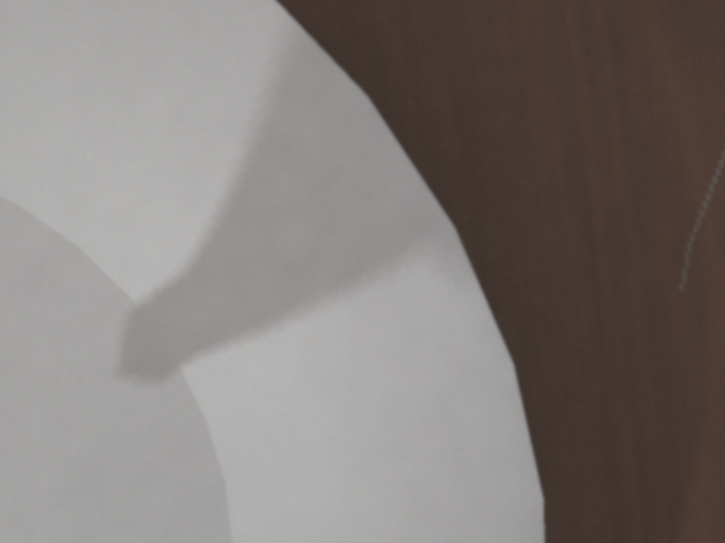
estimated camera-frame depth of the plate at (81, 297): 4.7 inches
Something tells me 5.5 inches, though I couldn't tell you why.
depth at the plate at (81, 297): 4.7 inches
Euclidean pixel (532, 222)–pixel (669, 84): 1.1 inches
